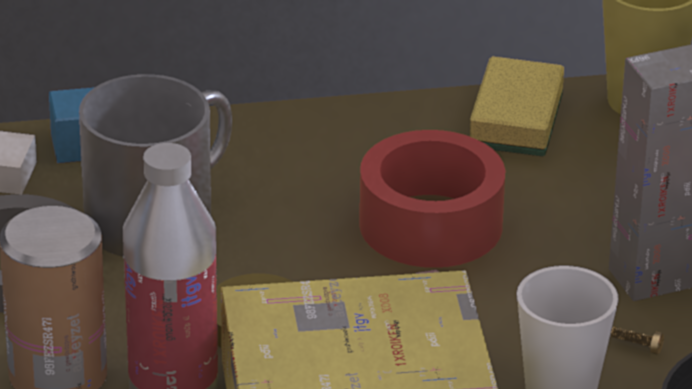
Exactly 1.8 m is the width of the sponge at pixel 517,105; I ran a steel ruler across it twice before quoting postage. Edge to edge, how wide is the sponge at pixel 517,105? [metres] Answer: 1.8 m can't be right. It looks like about 0.06 m.
